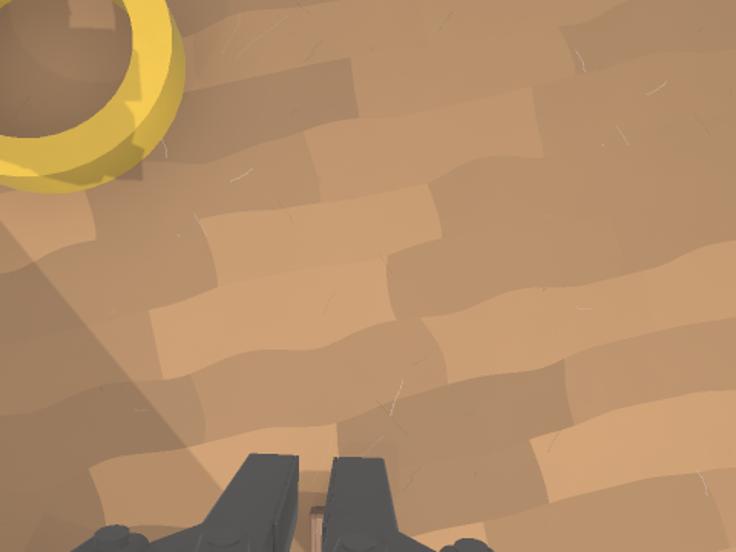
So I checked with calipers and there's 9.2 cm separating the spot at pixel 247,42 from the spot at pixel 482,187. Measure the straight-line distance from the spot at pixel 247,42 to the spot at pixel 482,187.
According to the information above, 9.2 cm.

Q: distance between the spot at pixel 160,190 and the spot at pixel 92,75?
4.5 cm

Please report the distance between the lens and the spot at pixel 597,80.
23.7 cm.

